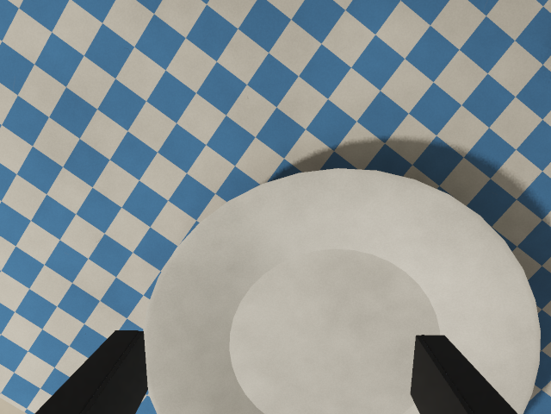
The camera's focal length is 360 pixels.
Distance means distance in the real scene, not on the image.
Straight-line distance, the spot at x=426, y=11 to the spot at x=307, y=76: 6.5 cm.
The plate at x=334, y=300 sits 20.8 cm from the camera.
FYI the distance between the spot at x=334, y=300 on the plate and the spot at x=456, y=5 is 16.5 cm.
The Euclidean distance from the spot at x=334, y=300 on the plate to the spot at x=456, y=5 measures 16.5 cm.
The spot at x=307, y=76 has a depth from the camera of 18.6 cm.
